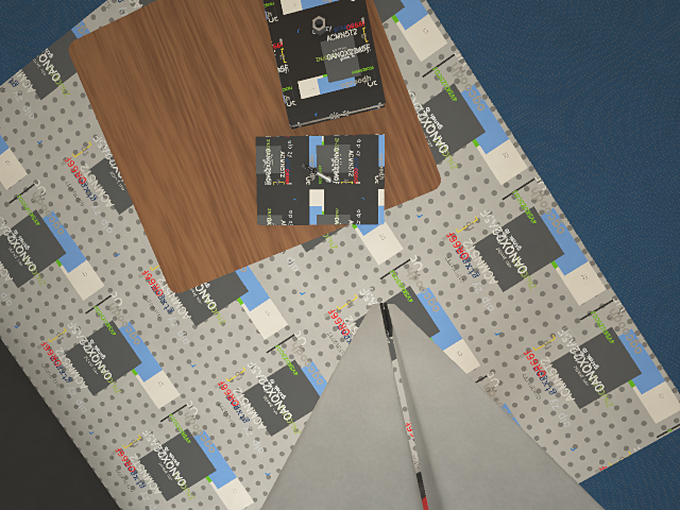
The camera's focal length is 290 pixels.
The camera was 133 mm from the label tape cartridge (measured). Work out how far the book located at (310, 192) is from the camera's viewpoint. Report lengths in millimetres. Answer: 394 mm
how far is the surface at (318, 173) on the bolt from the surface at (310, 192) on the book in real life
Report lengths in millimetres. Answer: 27 mm
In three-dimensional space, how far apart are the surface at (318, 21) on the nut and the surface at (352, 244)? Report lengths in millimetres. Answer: 291 mm
